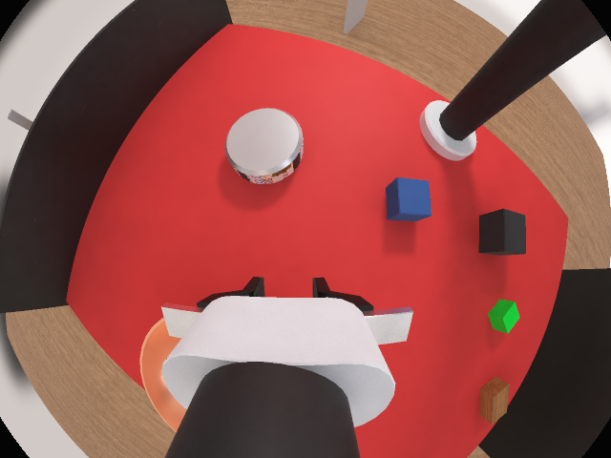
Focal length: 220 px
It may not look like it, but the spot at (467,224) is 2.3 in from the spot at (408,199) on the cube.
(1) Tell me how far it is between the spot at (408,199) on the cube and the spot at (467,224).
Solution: 2.3 in
